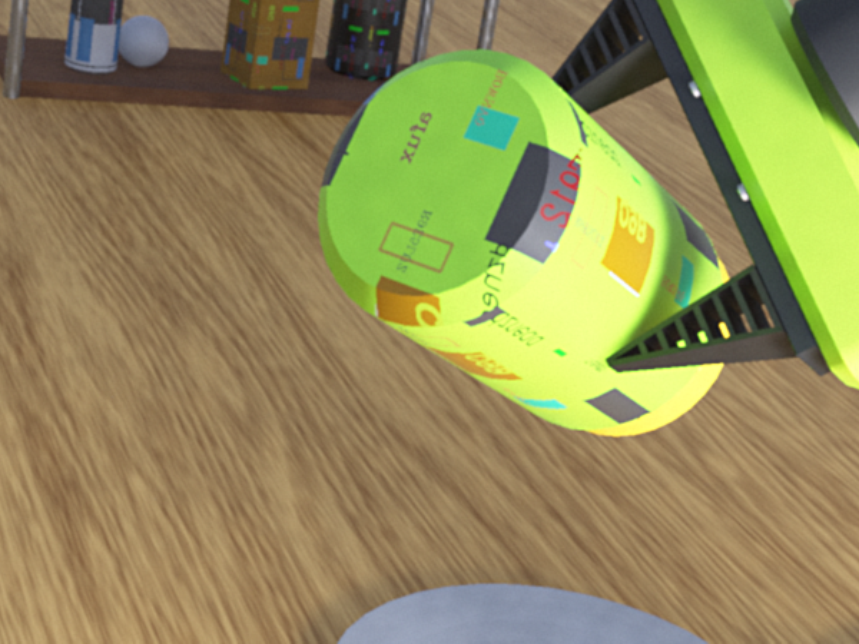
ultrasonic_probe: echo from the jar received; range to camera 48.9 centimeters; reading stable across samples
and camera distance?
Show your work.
Distance from the camera = 48.9 cm (given)
Answer: 48.9 cm
